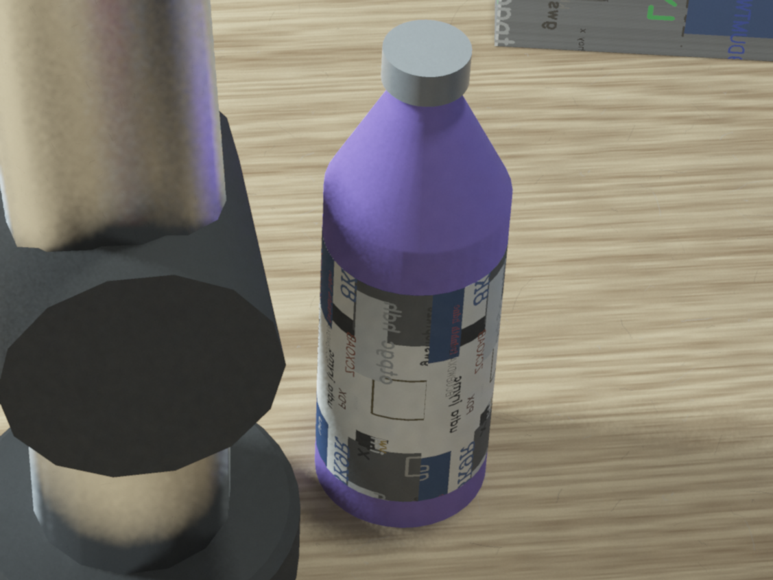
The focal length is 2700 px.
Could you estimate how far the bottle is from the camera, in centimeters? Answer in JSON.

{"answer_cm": 93.3}

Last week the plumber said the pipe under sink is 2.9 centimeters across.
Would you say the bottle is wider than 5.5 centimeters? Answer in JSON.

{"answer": true}

